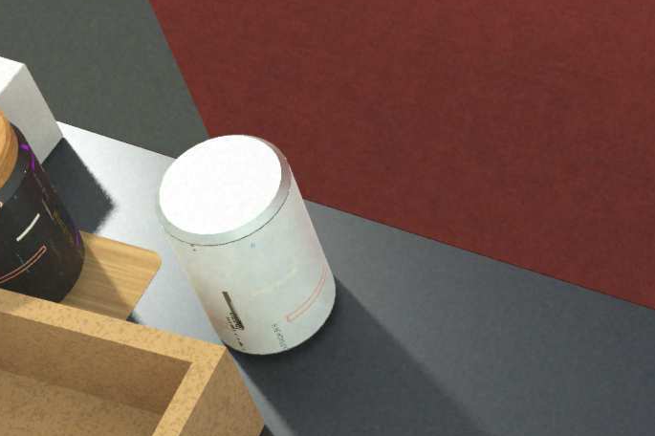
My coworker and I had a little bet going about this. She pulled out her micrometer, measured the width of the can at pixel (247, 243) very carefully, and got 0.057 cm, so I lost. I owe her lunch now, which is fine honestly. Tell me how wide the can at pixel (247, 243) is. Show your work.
0.057 cm can't be right, so I'll go by the picture.
Distance from the camera ≈ 87.5 cm
Edges: (186, 275), (308, 214)
Apparent size = sqrt((308 - 186)^2 + (275 - 214)^2) = 136 px
Focal length ≈ 1640 px
Real size = distance from the camera * apparent size / focal length = 87.5 * 136 / 1640 = 7.3 cm
